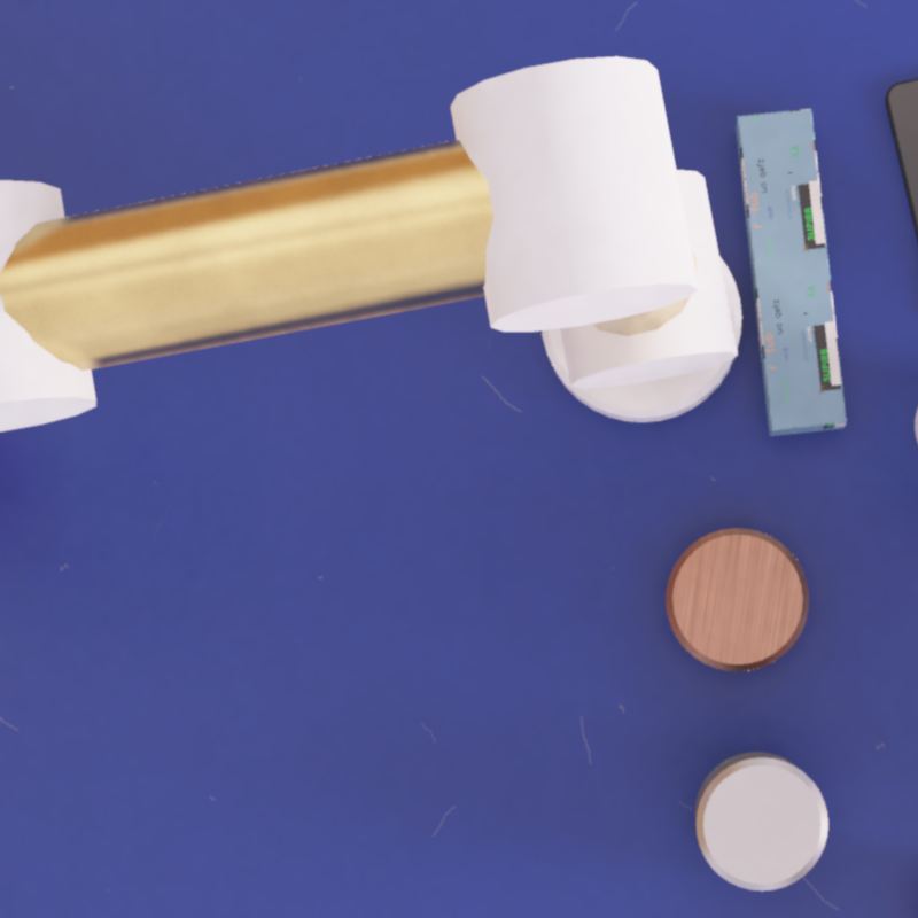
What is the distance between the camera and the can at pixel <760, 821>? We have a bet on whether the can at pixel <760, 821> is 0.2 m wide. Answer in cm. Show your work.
Physical span ~ 7.7 cm
Endpoints: (710, 772), (808, 870)
Span in the image = sqrt((808 - 710)**2 + (870 - 772)**2) = 139 px
Focal length ~ 2520 px
Depth = focal length * physical span / span in the image = 2520 * 7.7 / 139 = 139.6 cm
